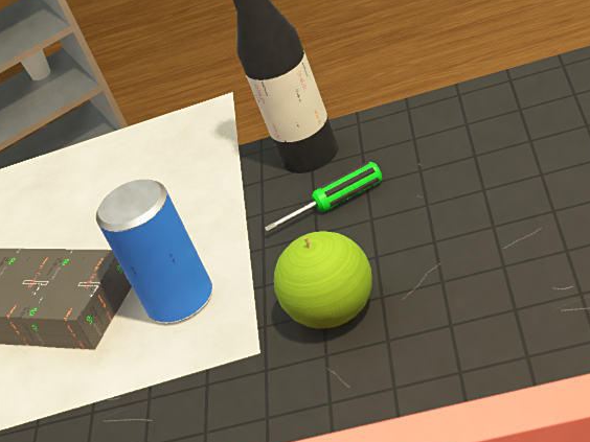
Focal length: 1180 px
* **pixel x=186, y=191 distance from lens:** 1210 mm.
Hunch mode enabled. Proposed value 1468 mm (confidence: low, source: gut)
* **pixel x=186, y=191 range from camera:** 1210 mm.
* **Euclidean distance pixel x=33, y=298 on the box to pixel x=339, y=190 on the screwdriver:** 301 mm.
